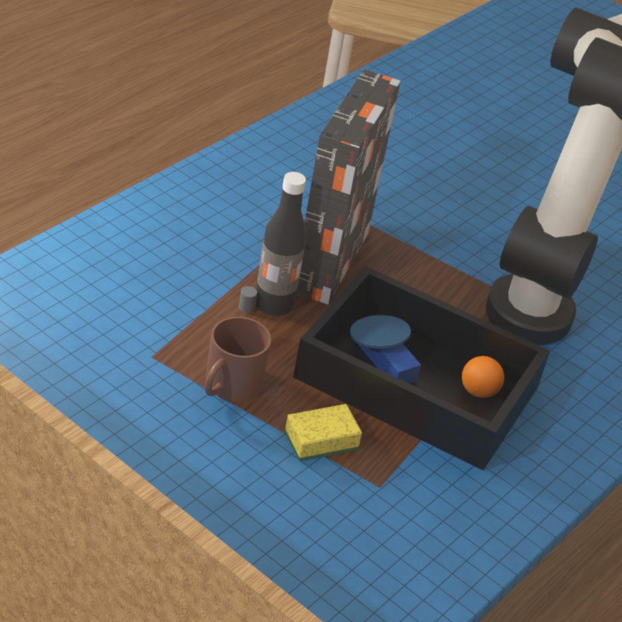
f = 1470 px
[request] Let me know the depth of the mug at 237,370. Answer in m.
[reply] 2
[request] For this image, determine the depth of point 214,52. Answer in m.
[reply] 3.9
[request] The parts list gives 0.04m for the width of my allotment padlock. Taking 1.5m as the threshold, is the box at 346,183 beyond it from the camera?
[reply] yes
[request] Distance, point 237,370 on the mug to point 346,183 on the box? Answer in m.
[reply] 0.3
